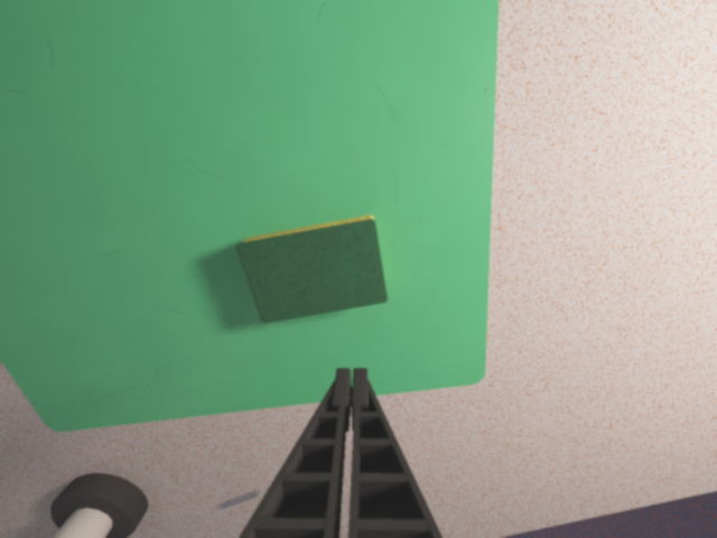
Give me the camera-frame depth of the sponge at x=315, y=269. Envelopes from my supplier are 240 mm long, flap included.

196 mm.

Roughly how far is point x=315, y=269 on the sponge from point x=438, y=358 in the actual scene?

148 mm.

